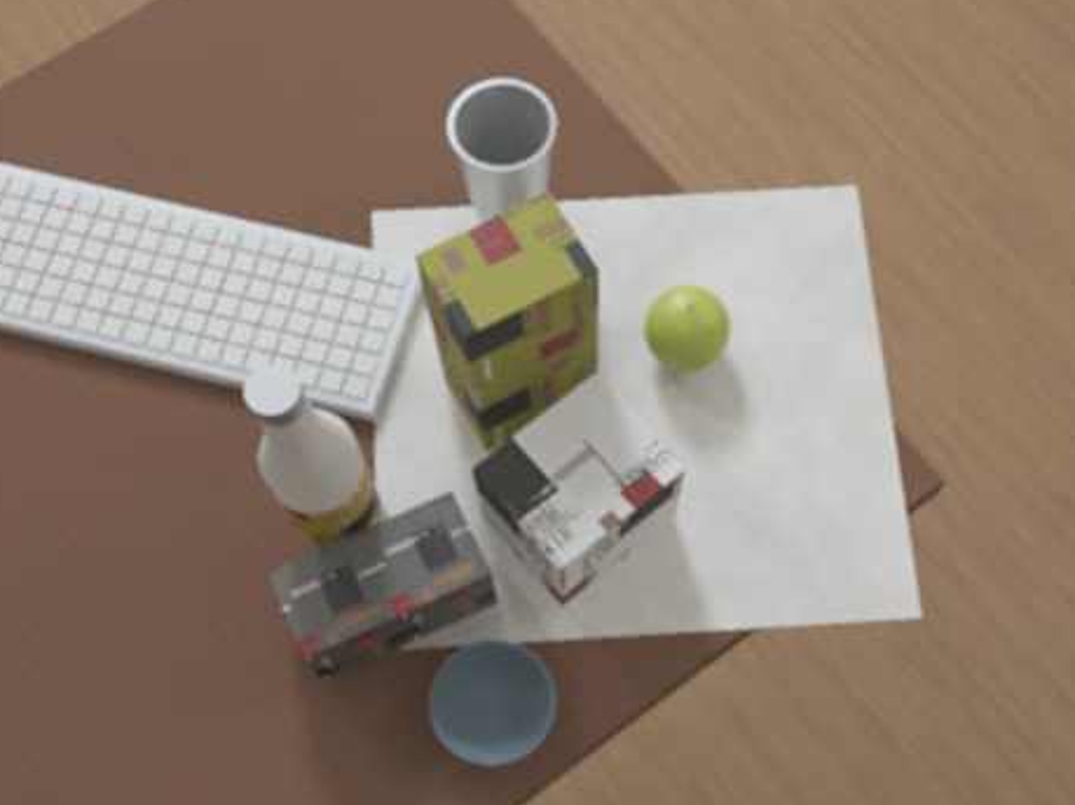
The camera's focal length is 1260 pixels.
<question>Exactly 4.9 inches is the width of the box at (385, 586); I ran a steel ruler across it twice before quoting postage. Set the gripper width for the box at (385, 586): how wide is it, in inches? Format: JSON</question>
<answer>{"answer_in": 4.9}</answer>
